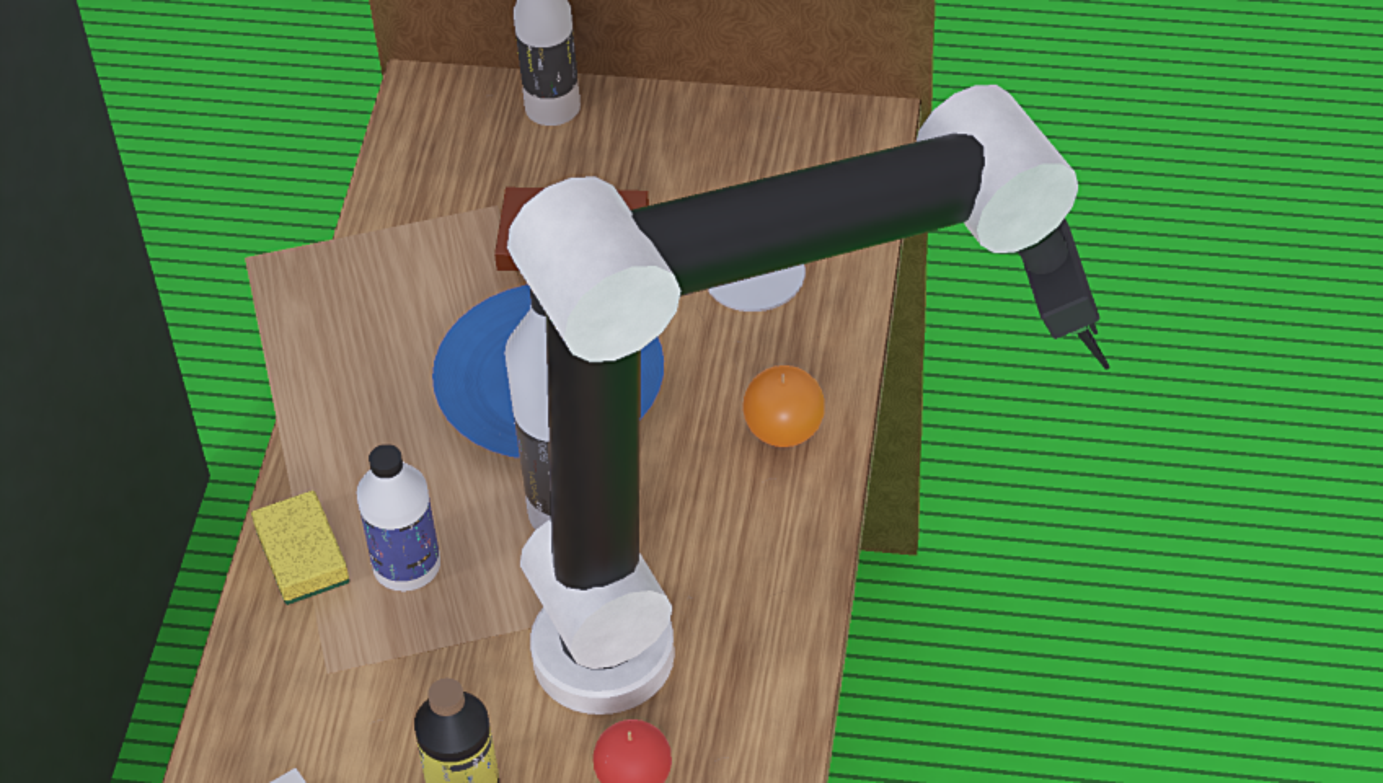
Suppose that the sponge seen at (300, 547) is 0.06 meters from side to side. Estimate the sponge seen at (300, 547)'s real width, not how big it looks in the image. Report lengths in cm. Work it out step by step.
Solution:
True span = 6.0 cm (from the question)
So the width is 6.0 cm.
